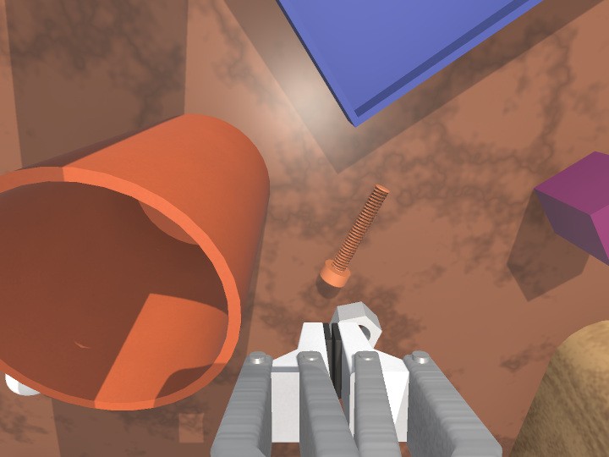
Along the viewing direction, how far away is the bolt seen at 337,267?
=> 182 millimeters.
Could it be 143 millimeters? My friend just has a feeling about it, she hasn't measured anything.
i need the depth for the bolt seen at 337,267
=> 182 millimeters.
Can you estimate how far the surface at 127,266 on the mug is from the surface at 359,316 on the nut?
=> 120 millimeters.
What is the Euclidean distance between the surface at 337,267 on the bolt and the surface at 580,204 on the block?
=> 112 millimeters.
